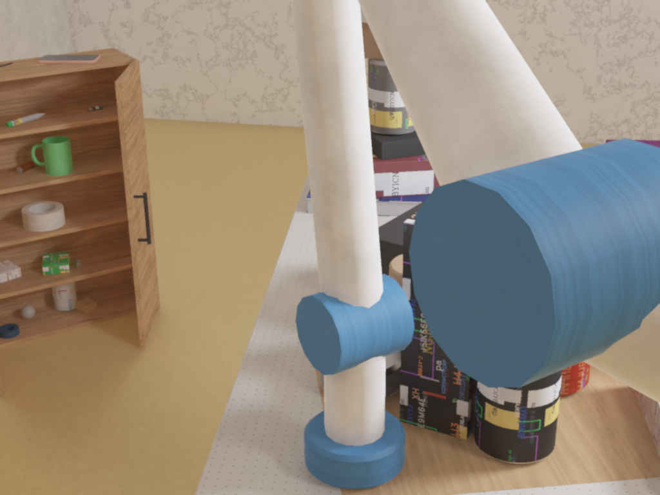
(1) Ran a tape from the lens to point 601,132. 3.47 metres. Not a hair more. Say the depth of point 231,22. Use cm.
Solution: 362.6 cm.
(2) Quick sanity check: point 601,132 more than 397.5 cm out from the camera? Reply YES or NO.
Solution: NO.
